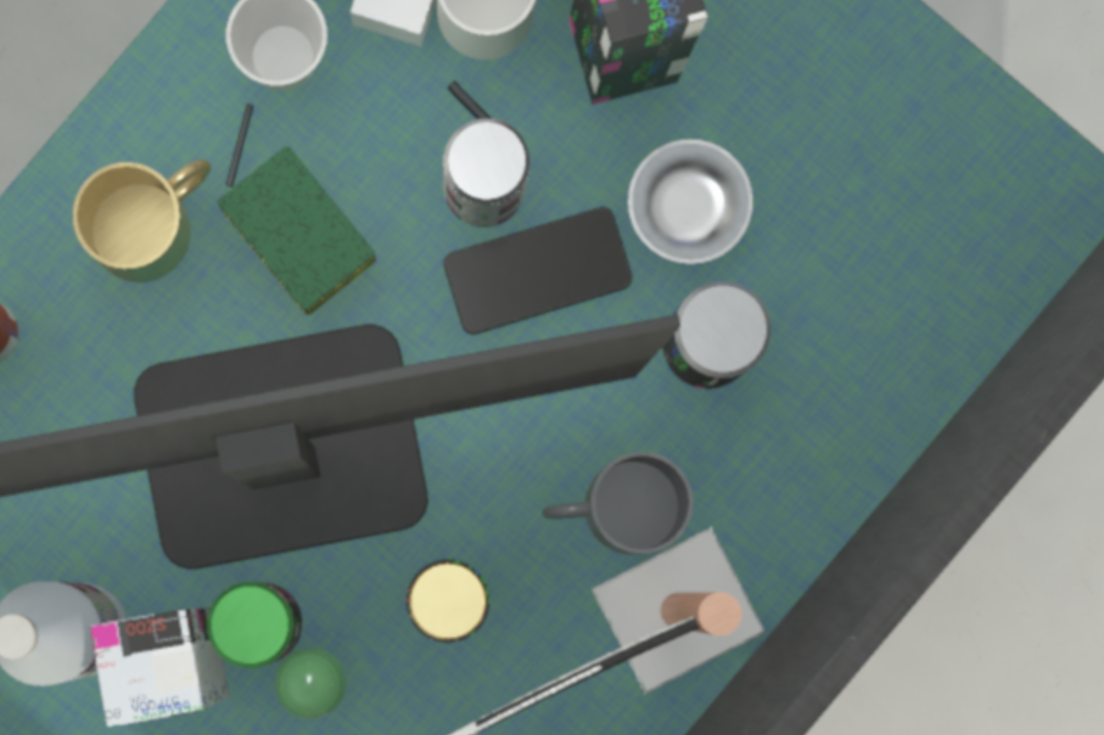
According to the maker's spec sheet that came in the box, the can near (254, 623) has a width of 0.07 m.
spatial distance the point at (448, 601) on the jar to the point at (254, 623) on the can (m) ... 0.15
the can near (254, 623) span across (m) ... 0.07
